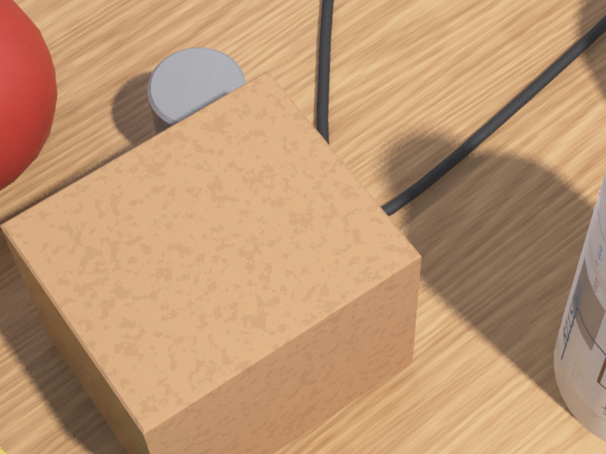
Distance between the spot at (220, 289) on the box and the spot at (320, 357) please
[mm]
37 mm
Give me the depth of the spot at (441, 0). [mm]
541 mm
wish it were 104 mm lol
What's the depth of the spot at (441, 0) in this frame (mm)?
541 mm
